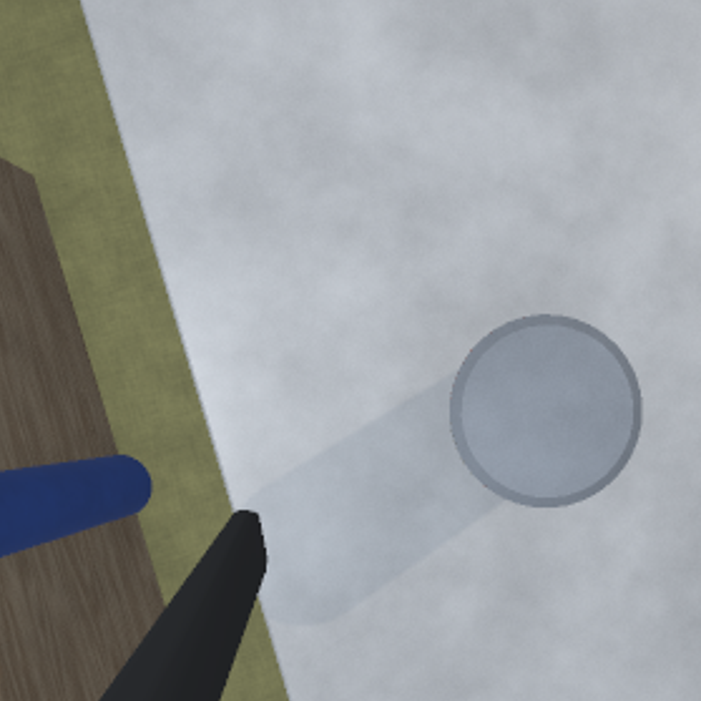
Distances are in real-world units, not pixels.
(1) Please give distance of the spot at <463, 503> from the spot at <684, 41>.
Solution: Going straight from the spot at <463, 503> to the spot at <684, 41> covers 25.3 cm.
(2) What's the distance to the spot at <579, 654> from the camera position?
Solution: The depth of the spot at <579, 654> is 34.8 cm.
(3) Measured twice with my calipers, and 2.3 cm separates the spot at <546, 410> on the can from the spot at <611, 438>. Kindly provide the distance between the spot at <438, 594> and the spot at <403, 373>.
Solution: The straight-line distance between the spot at <438, 594> and the spot at <403, 373> is 10.7 cm.
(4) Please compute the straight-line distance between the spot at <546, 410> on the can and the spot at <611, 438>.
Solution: As the crow flies, the spot at <546, 410> on the can to the spot at <611, 438> is 2.3 cm.
